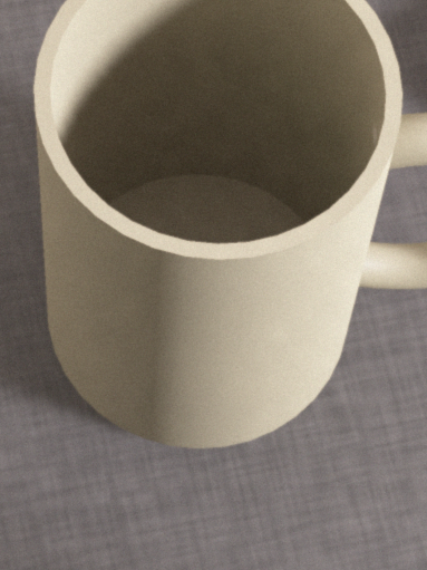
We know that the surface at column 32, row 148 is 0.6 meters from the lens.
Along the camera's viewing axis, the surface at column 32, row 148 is 0.6 meters out.
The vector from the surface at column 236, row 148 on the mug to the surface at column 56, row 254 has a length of 0.082 meters.
